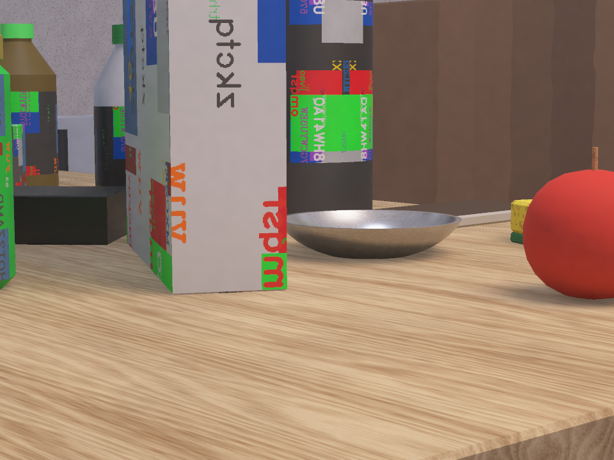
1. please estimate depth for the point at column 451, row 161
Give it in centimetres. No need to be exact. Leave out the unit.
250
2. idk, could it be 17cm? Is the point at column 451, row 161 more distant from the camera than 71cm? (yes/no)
Yes
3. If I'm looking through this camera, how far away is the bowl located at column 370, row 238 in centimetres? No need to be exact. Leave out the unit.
69
